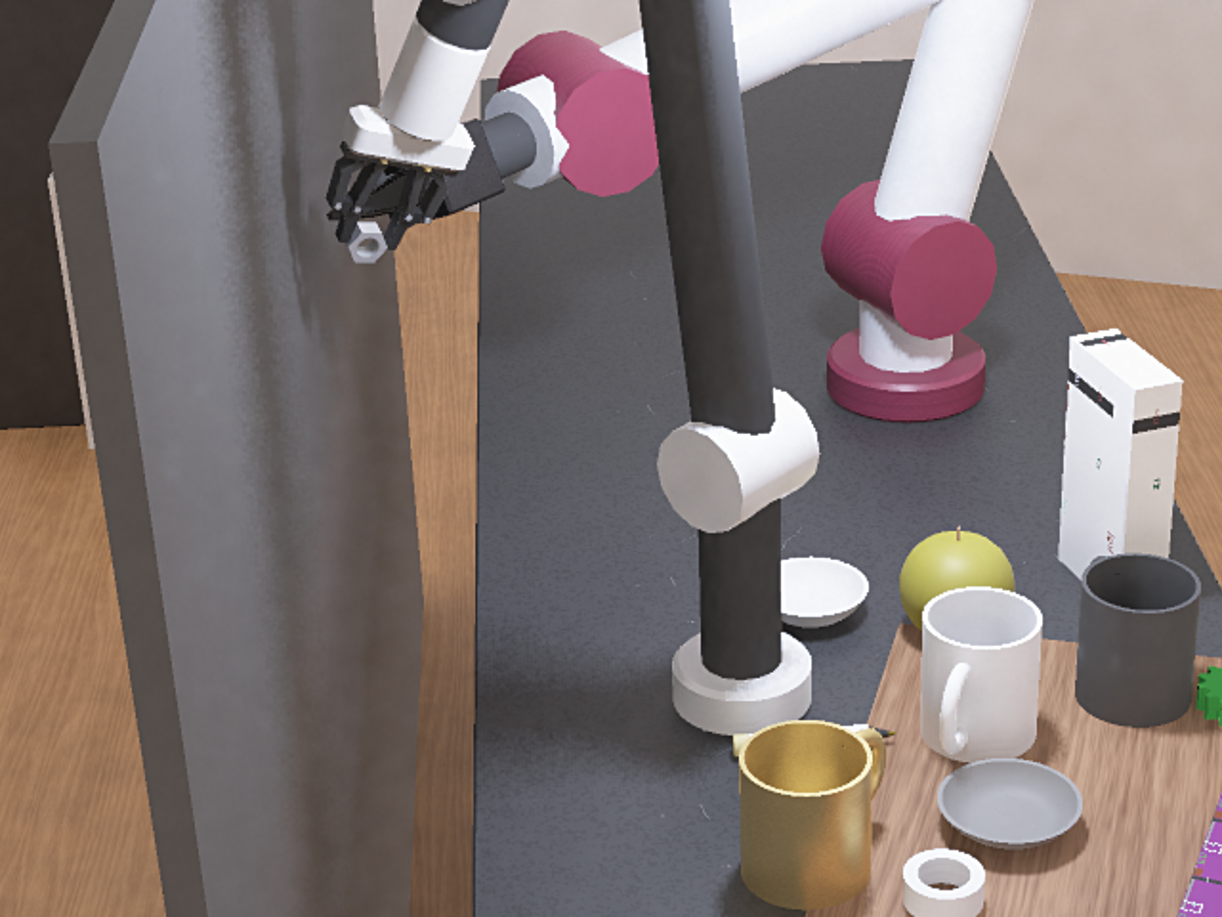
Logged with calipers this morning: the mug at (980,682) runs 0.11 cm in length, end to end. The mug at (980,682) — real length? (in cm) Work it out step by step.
0.11 cm can't be right, so I'll go by the picture.
Depth ≈ 159.3 cm
Edge pixels: (978, 759), (983, 589)
Size in pixels = √((983 - 978)² + (759 - 589)²) = 170 px
Focal length ≈ 2430 px
Actual size = depth · size in pixels / focal length = 159.3 · 170 / 2430 = 11.1 cm
